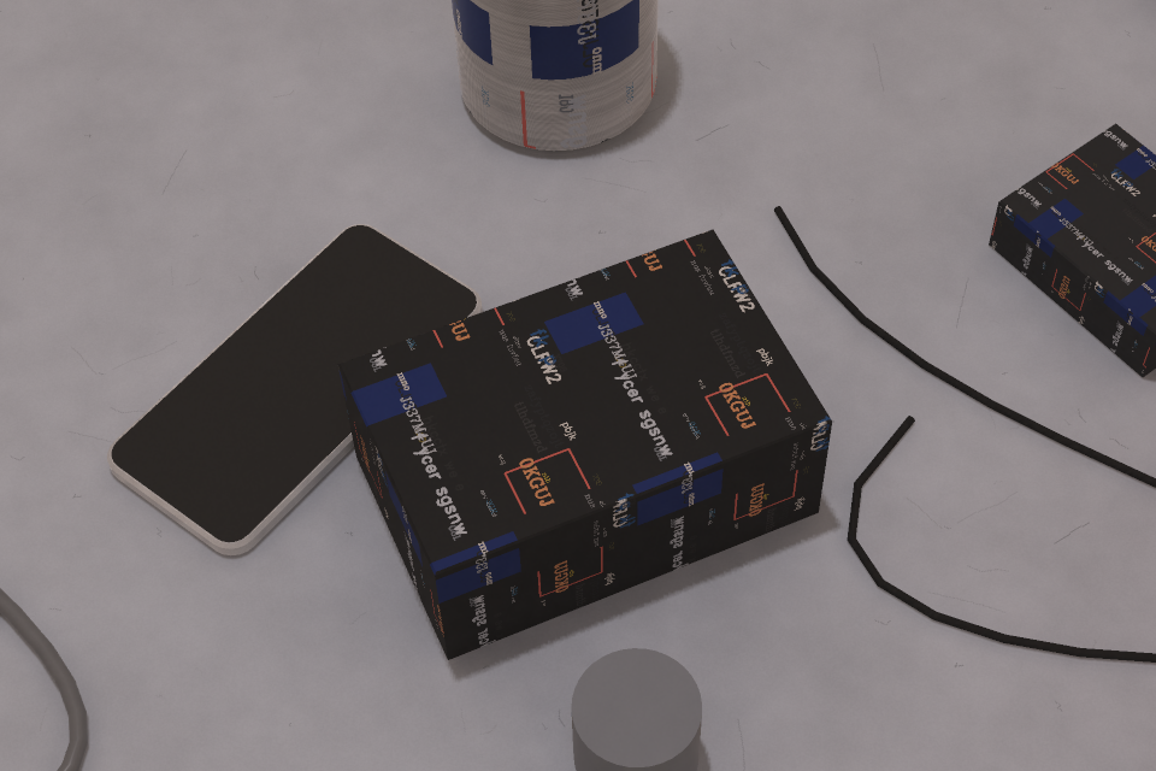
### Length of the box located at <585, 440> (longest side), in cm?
About 16.2 cm.

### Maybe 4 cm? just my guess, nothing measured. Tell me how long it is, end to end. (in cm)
About 16.2 cm.

